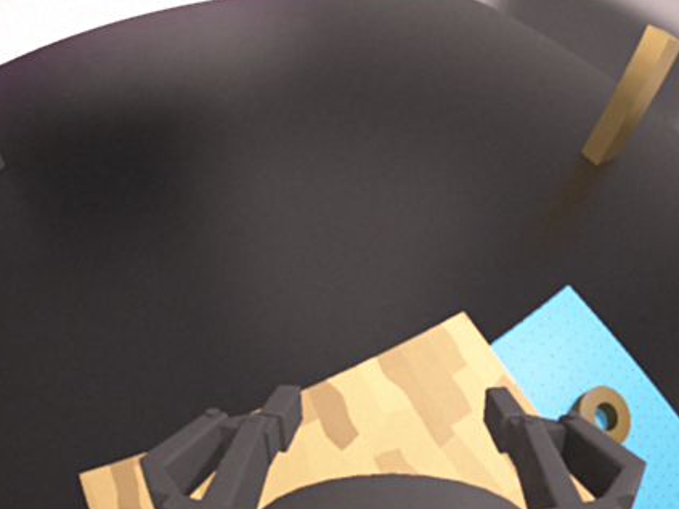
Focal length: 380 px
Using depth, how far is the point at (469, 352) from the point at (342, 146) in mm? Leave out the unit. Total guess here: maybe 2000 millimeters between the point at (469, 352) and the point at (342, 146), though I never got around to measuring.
1588
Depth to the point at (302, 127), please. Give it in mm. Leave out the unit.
1885
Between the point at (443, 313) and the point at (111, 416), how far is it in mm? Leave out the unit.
1158
